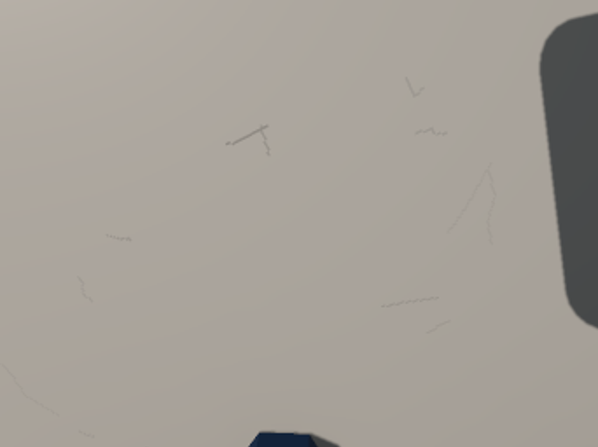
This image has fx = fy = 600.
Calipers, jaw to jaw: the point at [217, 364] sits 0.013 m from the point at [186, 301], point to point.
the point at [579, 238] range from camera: 0.09 m
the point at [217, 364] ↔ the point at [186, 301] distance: 0.013 m
